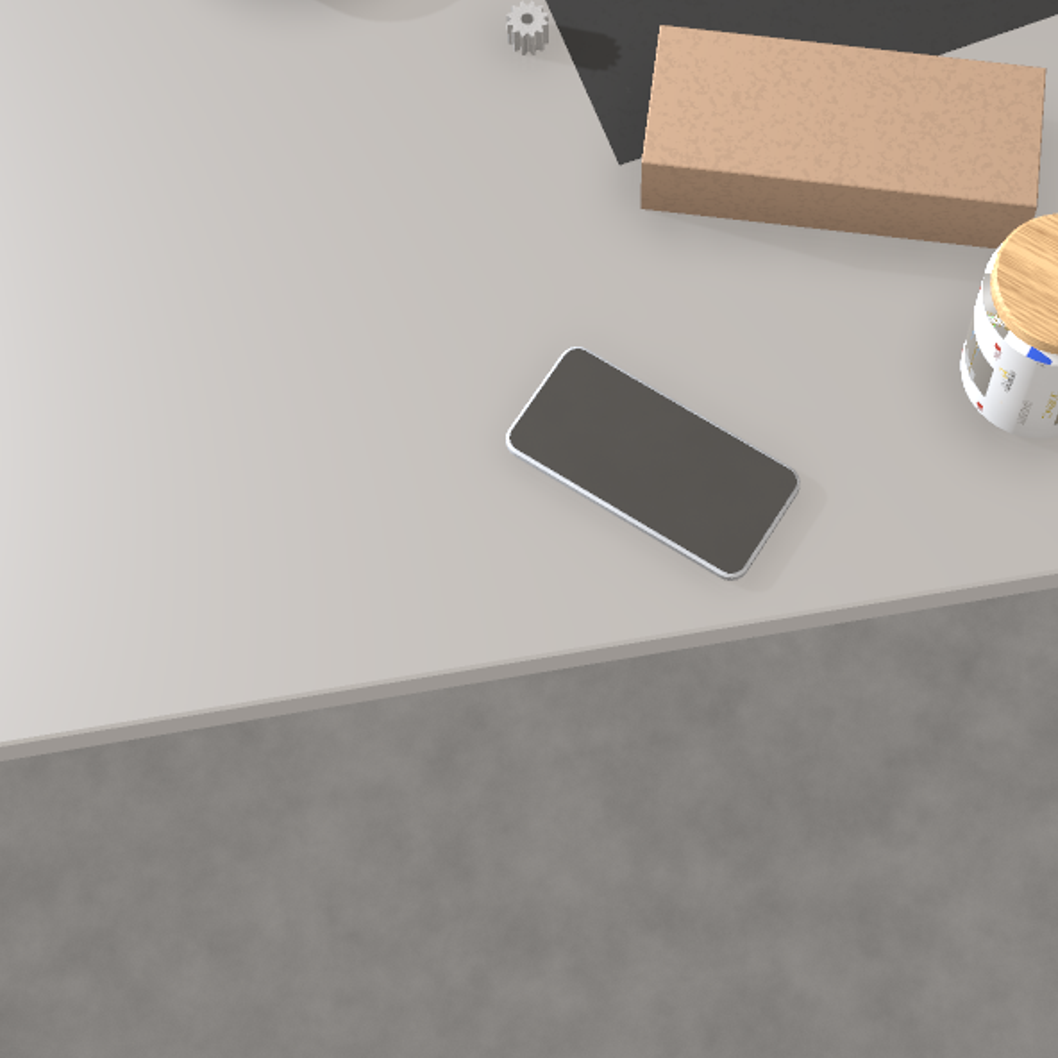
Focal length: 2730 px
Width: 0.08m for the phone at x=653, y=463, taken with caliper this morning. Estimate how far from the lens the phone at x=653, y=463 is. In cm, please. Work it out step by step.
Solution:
Real size = 8.0 cm (from the question)
Endpoints: (620, 516), (686, 406)
Size in the image = sqrt((686 - 620)^2 + (516 - 406)^2) = 128 px
Distance = focal length * real size / size in the image = 2730 * 8.0 / 128 = 170.6 cm
